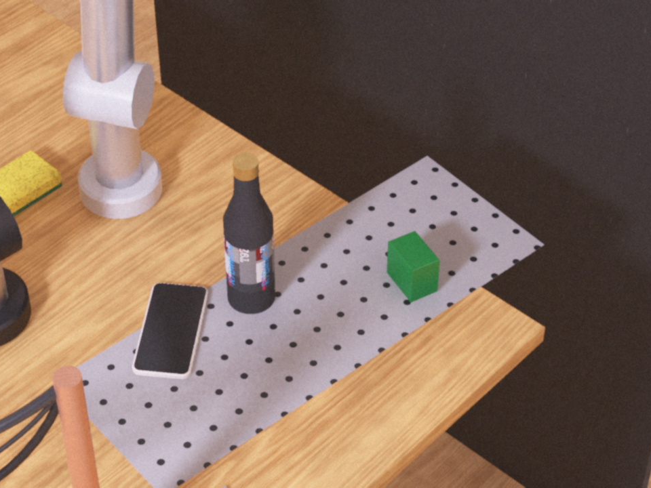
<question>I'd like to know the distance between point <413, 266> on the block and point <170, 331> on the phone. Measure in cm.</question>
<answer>31 cm</answer>
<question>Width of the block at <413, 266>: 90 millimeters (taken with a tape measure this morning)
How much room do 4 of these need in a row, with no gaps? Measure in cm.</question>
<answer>36 cm</answer>
